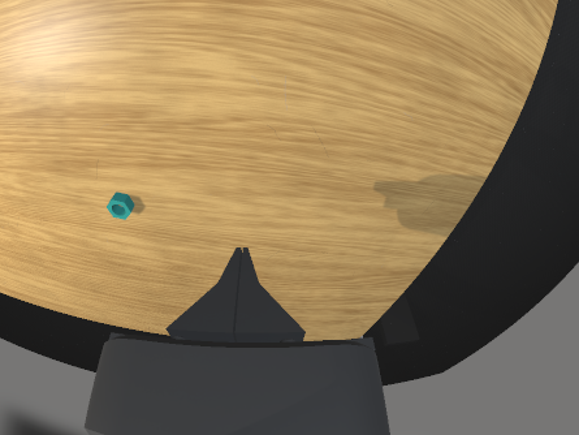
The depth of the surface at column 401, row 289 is 32.9 cm.
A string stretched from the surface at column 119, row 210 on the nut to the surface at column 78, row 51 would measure 12.8 cm.
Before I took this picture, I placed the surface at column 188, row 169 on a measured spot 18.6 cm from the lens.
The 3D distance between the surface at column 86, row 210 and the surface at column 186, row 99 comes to 14.2 cm.
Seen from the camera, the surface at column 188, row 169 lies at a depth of 18.6 cm.
